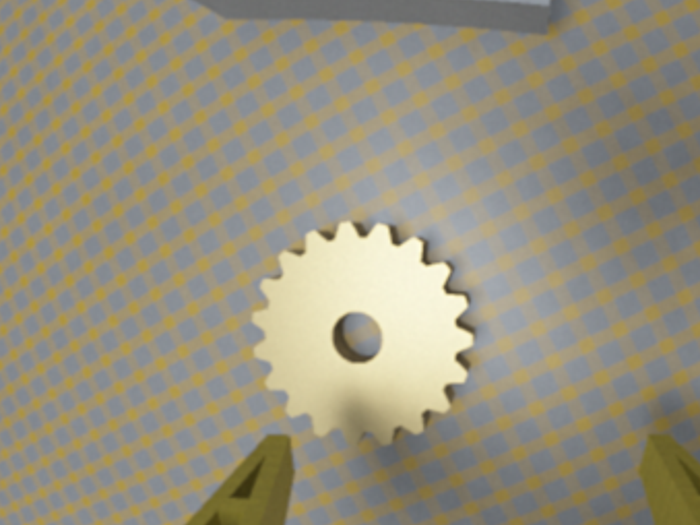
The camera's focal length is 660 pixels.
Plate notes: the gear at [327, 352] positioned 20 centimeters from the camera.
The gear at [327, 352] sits 20 centimeters from the camera.
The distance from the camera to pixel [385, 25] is 20.2 centimeters.
